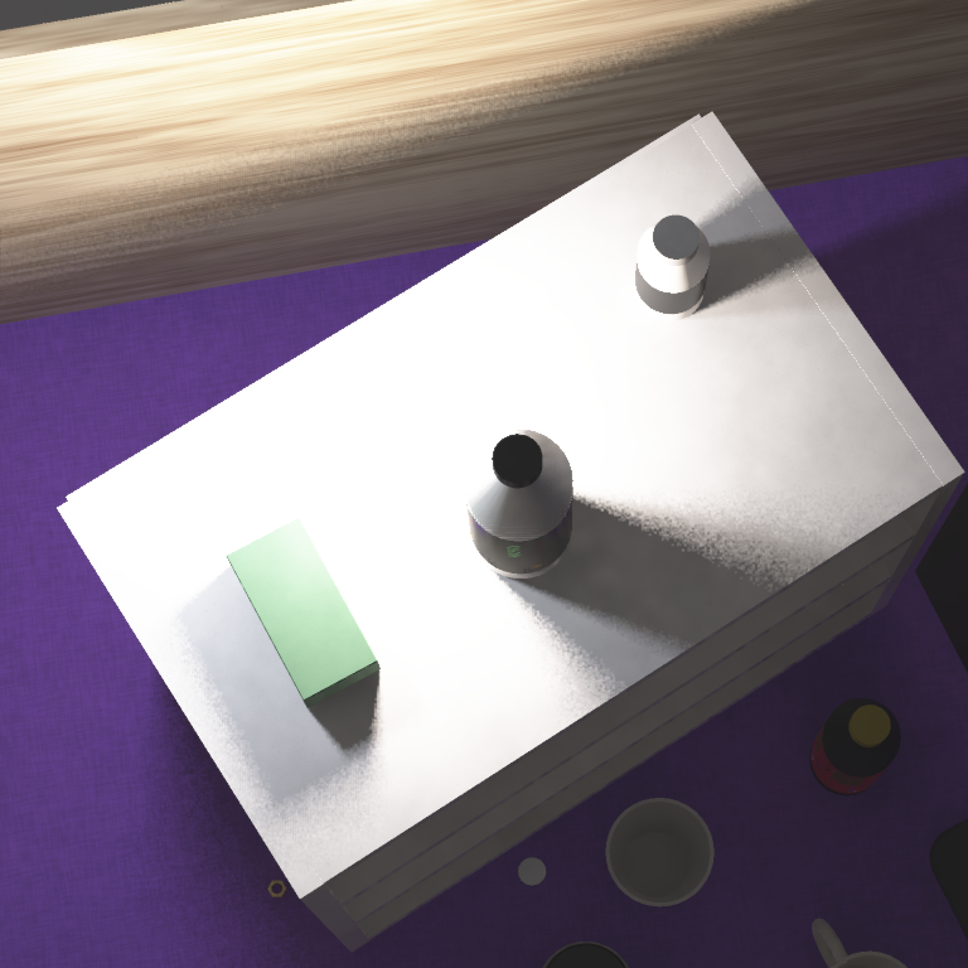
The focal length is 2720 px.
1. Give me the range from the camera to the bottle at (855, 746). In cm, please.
about 204 cm
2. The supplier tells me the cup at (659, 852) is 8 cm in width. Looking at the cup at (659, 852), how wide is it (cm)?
8 cm
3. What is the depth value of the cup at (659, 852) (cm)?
about 207 cm
